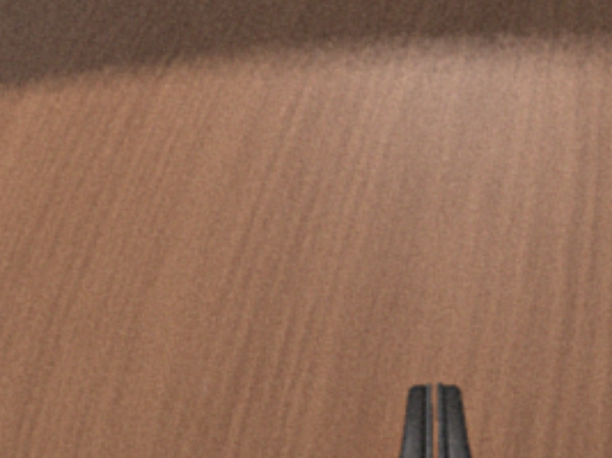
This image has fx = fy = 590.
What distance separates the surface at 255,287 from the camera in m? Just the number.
0.272

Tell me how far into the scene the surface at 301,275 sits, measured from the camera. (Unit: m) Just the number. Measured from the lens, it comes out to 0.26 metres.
0.26

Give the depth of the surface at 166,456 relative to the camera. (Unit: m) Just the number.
0.255

